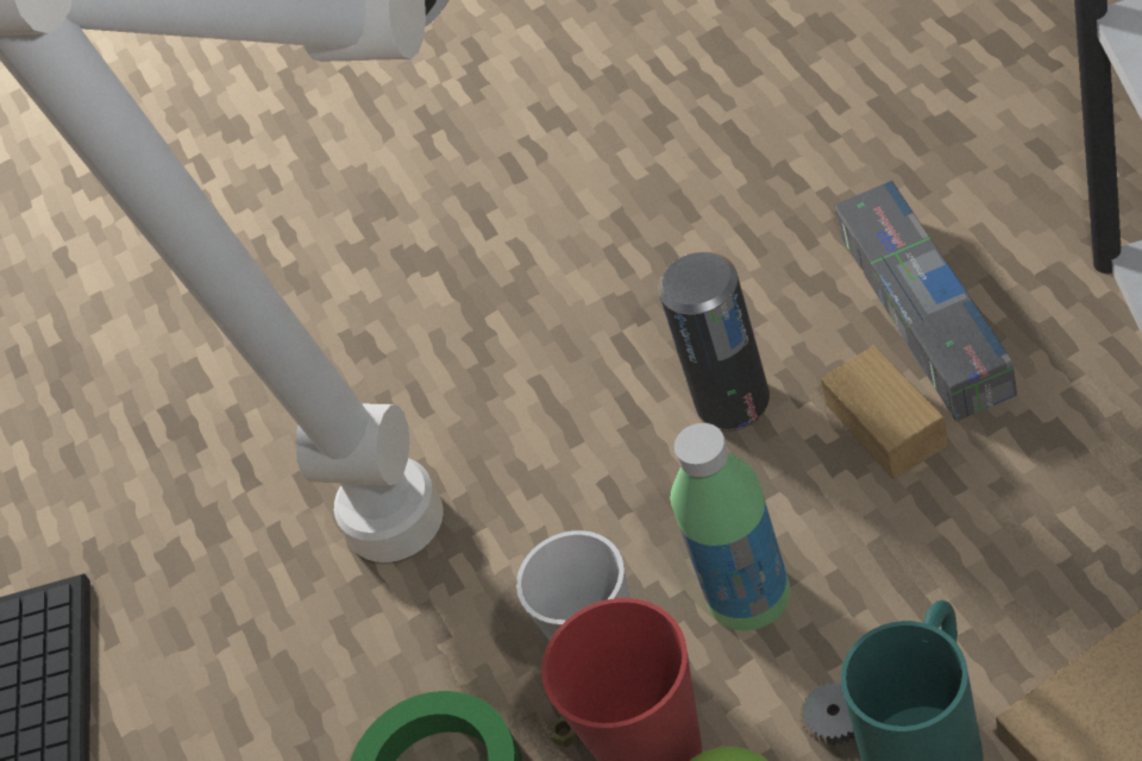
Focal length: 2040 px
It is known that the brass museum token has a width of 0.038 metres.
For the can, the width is 0.05 metres.
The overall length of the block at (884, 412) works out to 0.09 metres.
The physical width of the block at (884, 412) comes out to 0.05 metres.
